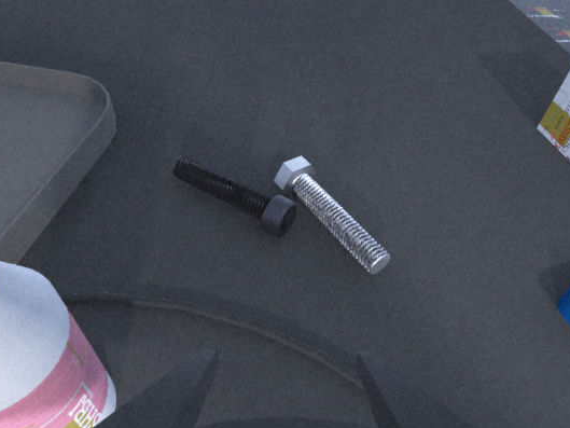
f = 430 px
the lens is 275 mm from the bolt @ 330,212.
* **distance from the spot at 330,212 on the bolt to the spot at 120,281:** 135 mm
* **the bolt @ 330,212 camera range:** 275 mm
